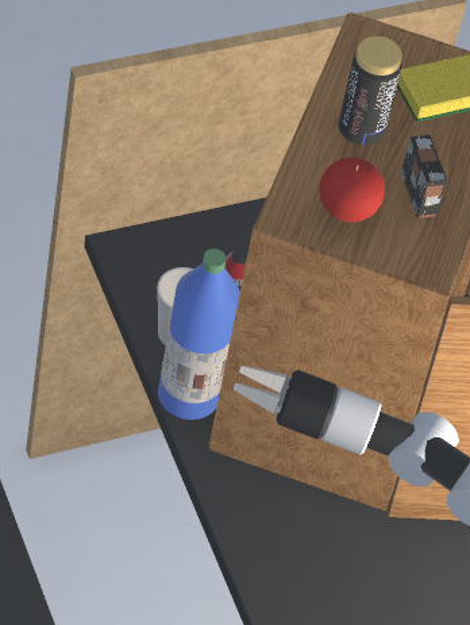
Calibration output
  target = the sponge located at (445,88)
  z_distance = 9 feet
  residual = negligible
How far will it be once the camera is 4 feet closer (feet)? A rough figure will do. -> 5
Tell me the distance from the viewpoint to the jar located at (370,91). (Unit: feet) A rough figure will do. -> 9
